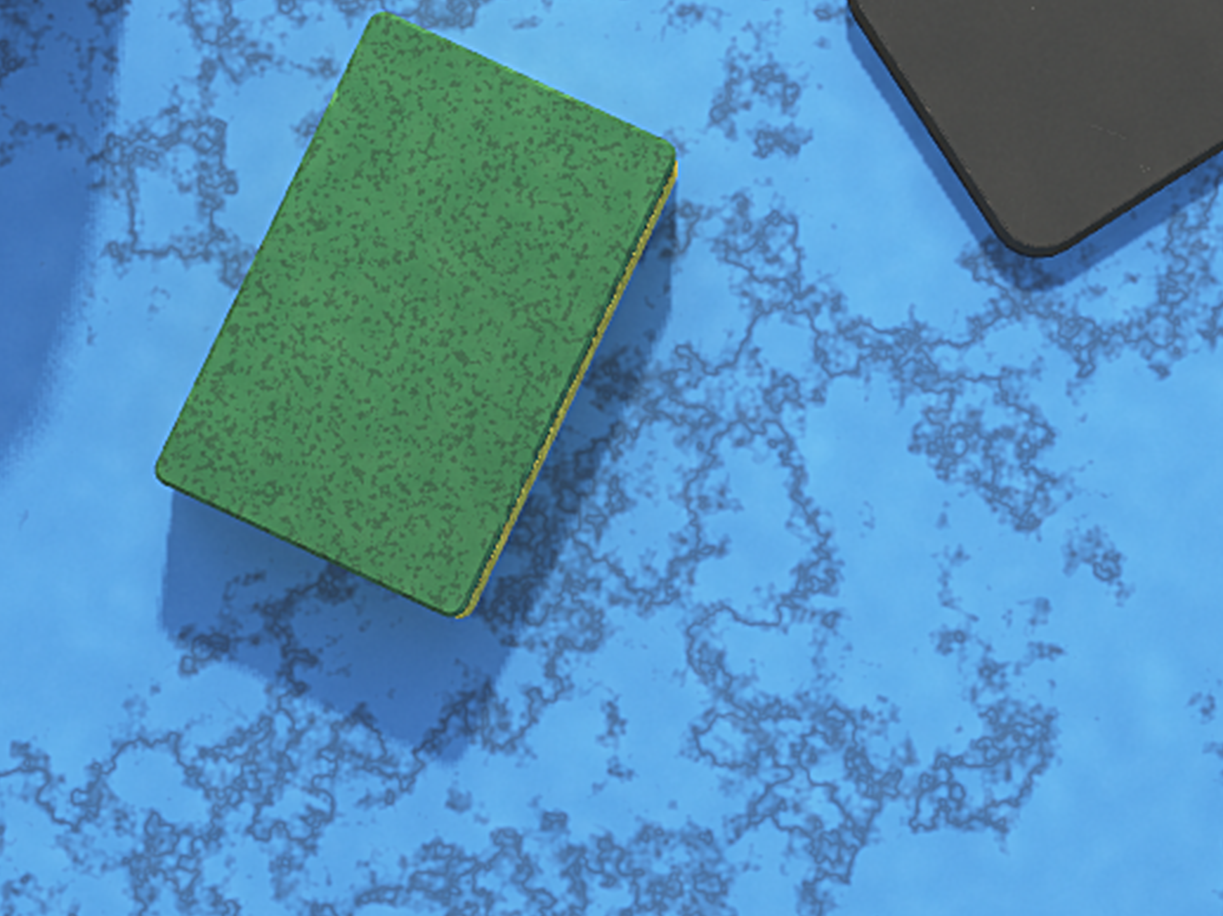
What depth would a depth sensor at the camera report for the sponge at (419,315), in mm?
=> Its depth is about 697 mm.
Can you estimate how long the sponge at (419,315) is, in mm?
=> 108 mm end to end.
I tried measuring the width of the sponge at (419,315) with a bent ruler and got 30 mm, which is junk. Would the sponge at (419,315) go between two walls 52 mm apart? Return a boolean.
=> False
